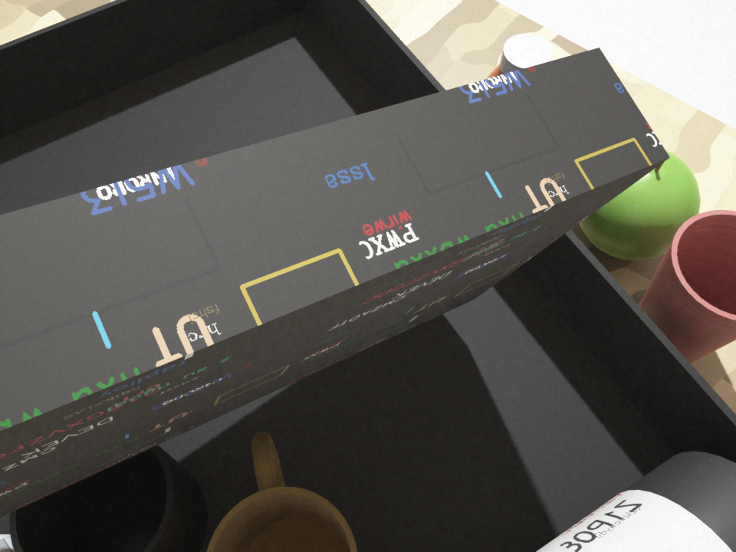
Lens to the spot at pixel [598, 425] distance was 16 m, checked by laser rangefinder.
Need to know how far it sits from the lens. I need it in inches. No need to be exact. About 16in, going by the photo. Is 16 m a typo?
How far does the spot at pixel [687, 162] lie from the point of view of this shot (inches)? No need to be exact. It's roughly 20in from the lens.
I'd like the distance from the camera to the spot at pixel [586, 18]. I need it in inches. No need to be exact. Depth: 70in.
